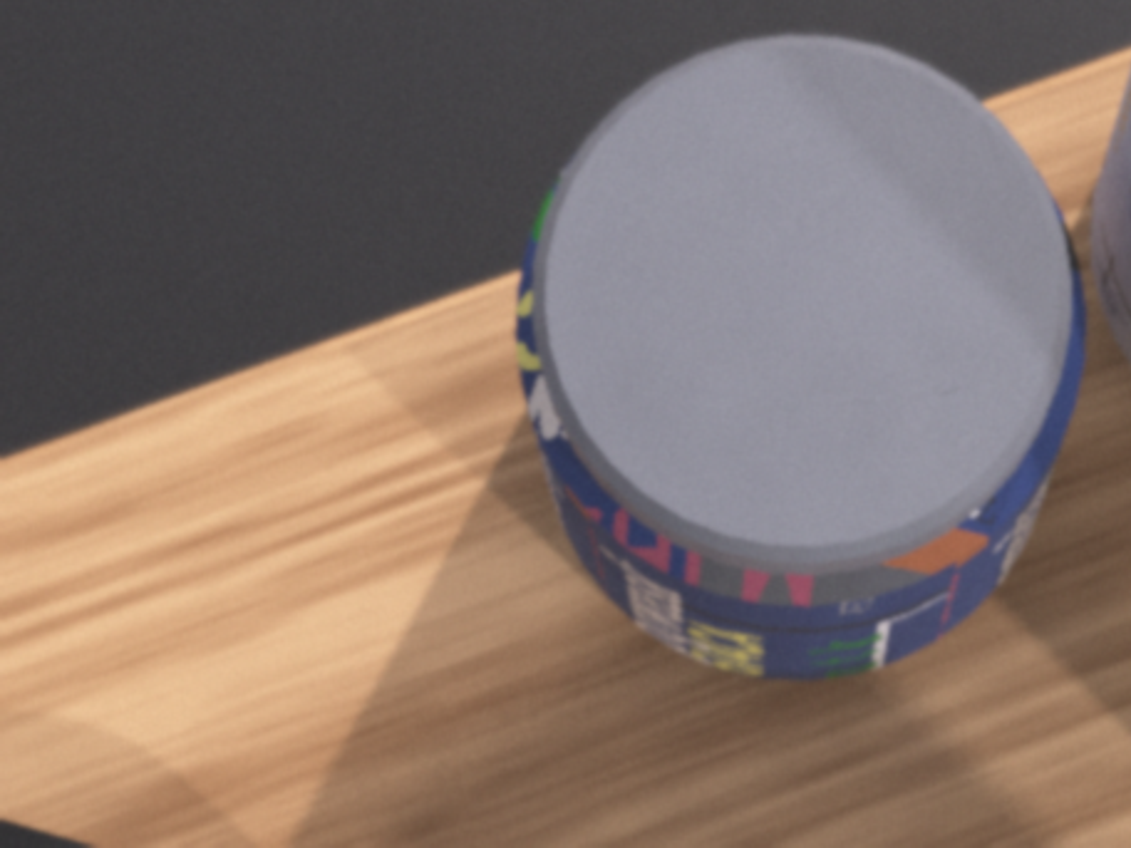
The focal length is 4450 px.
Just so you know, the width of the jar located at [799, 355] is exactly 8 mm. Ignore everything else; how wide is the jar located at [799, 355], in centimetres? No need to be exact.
8 mm can't be right. It looks like about 8 cm.
